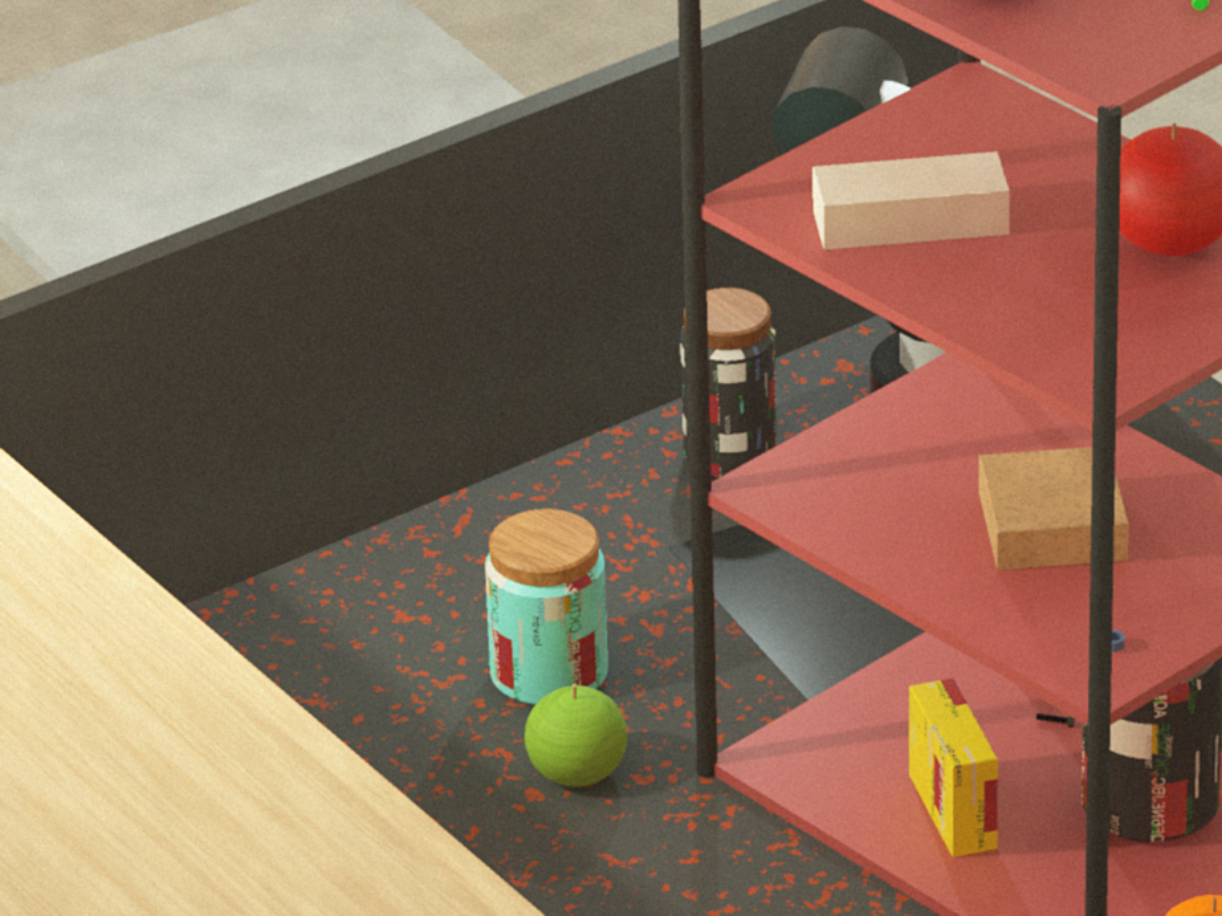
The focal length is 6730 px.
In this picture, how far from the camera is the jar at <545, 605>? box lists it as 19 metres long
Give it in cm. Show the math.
19 metres can't be right, so I'll go by the picture.
True size: about 12.1 cm
Edge pixels: (542, 509), (550, 692)
Apparent size = sqrt((550 - 542)^2 + (692 - 509)^2) = 183 px
Depth = focal length * true size / apparent size = 6730 * 12.1 / 183 = 445.0 cm
